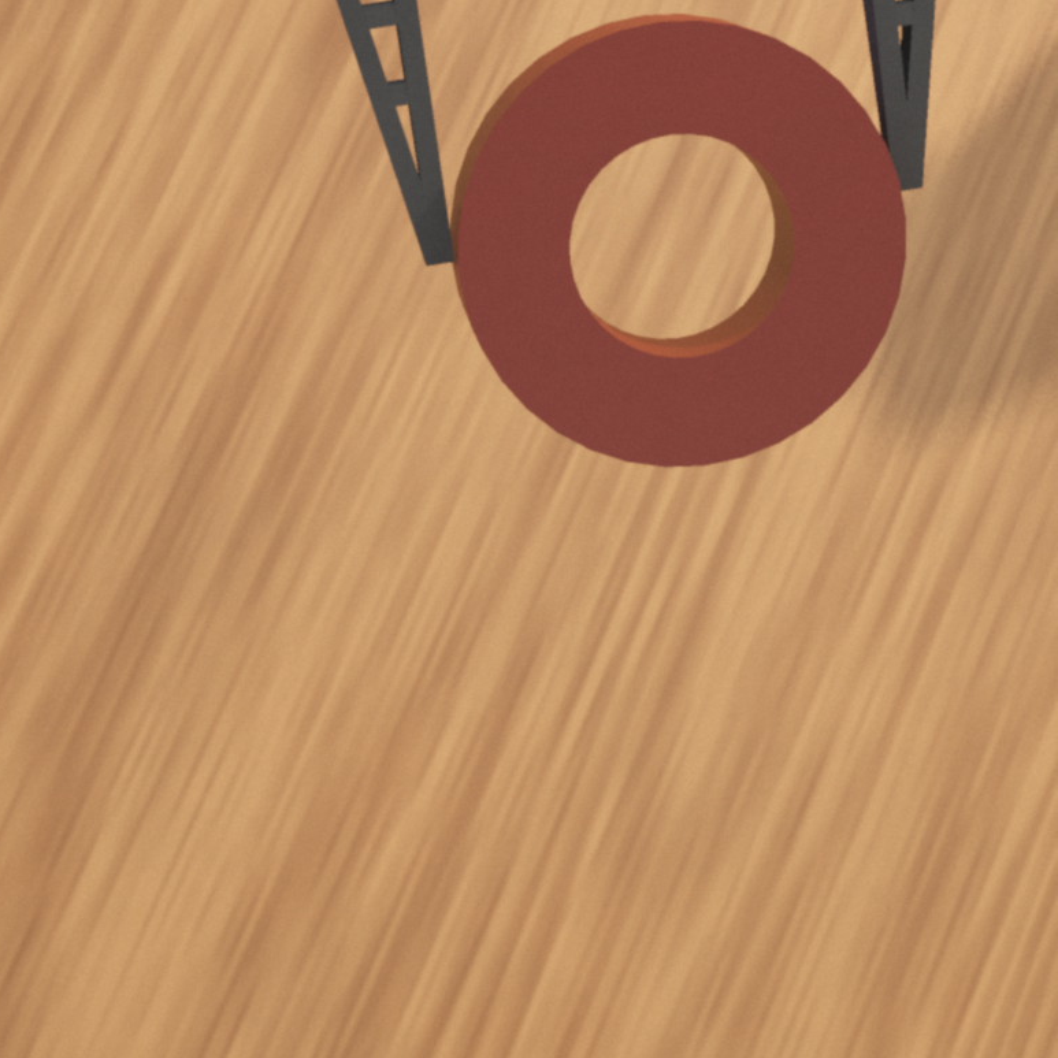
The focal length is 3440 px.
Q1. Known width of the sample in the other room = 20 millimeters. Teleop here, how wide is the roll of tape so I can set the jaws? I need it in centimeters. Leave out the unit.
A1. 6.5

